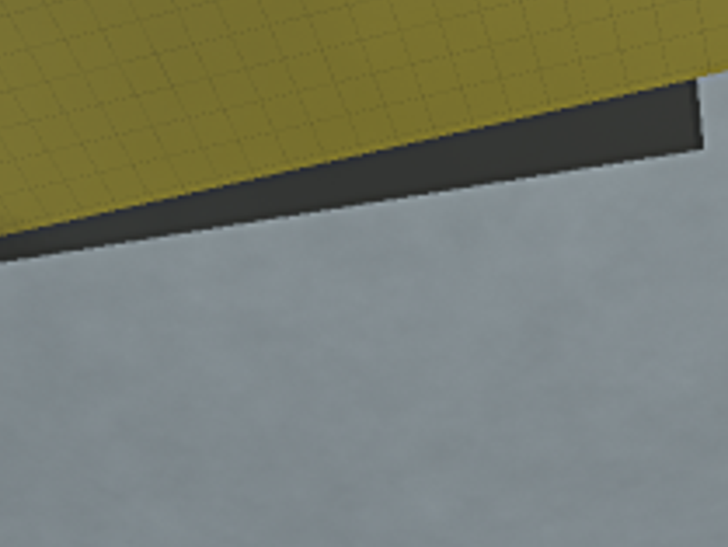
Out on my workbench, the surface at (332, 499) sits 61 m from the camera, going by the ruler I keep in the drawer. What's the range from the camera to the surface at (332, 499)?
About 61 inches, going by the photo. Is 61 m a typo?
